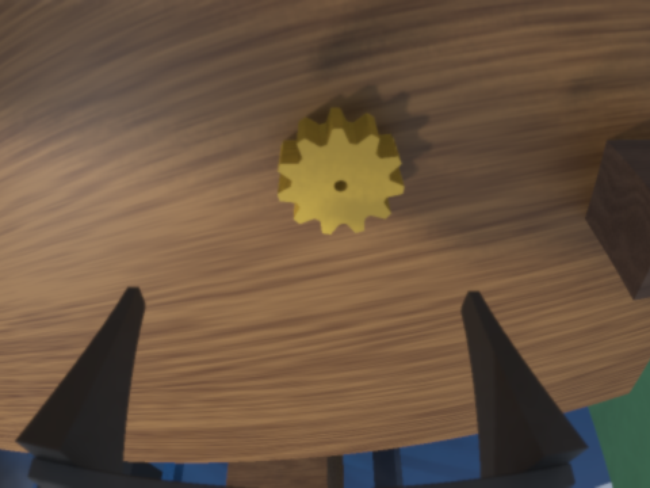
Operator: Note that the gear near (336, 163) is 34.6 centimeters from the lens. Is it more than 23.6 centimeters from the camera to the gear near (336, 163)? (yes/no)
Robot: Yes.
